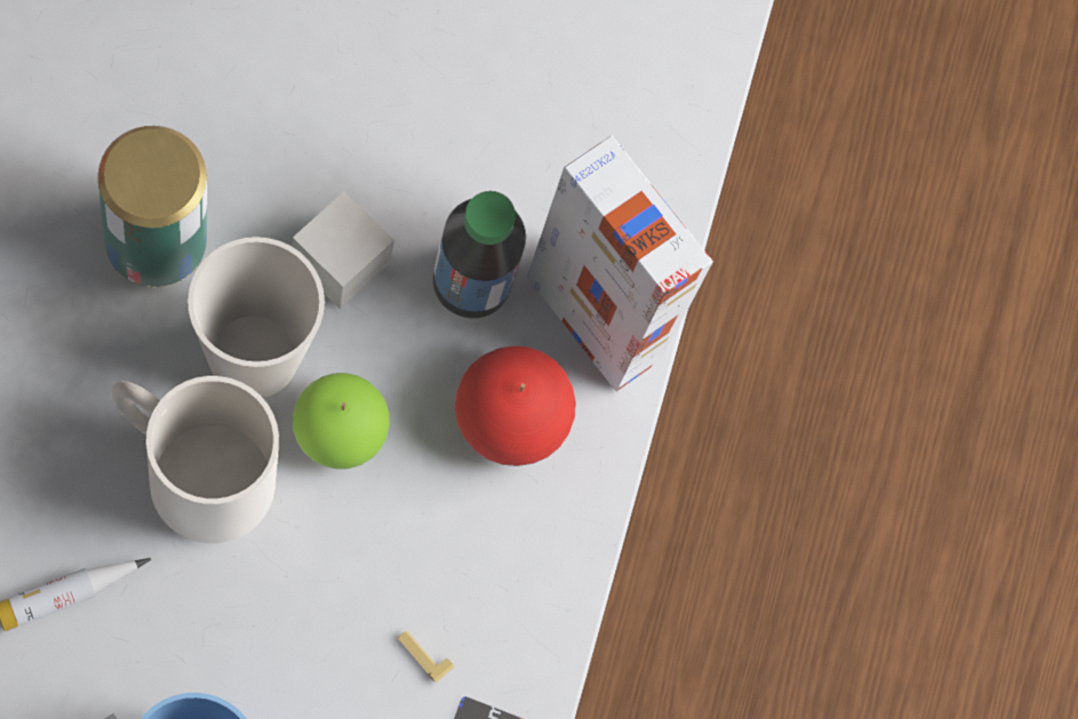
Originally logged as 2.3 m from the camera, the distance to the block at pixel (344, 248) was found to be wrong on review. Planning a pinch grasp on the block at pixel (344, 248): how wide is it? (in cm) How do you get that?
Depth ≈ 174.4 cm
Opposite edges: (317, 272), (373, 220)
Span in the image = √((373 − 317)² + (272 − 220)²) = 76 px
Focal length ≈ 2770 px
Physical span = depth × span in the image / focal length = 174.4 × 76 / 2770 = 4.8 cm
